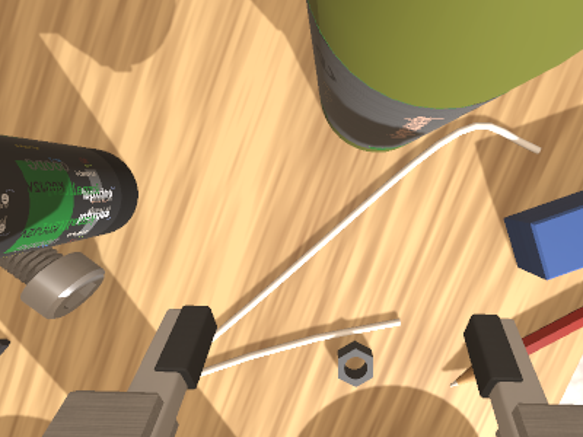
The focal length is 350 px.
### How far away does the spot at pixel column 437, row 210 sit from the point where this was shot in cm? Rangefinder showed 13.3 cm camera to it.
13.3

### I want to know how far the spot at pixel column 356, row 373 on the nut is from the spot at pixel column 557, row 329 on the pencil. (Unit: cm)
8.4

